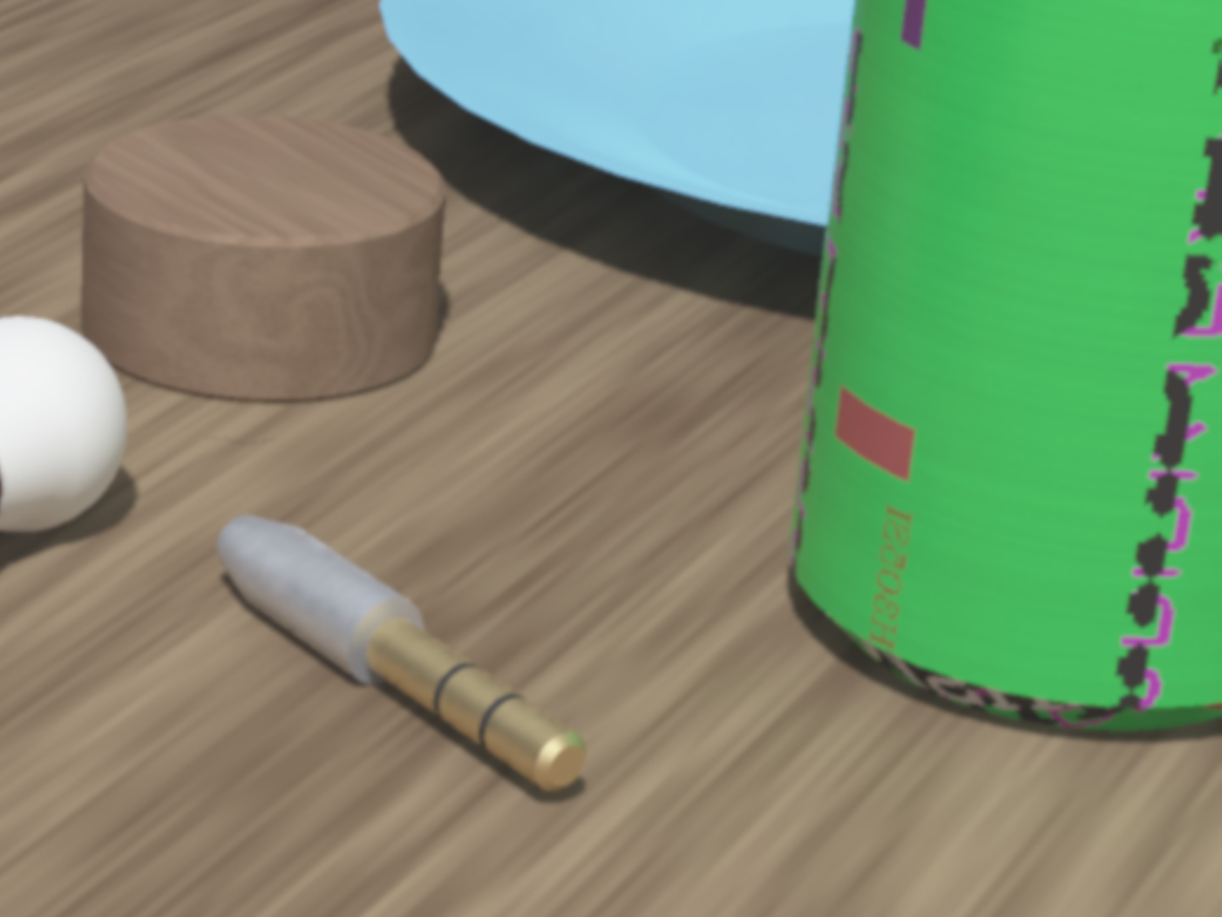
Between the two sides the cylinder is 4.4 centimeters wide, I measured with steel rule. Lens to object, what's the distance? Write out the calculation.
True size = 4.4 cm (as stated)
Opposite edges: (82, 255), (440, 262)
Apparent size = sqrt((440 - 82)**2 + (262 - 255)**2) = 358 px
Focal length ~ 3620 px
Depth = focal length * true size / apparent size = 3620 * 4.4 / 358 = 44.5 cm
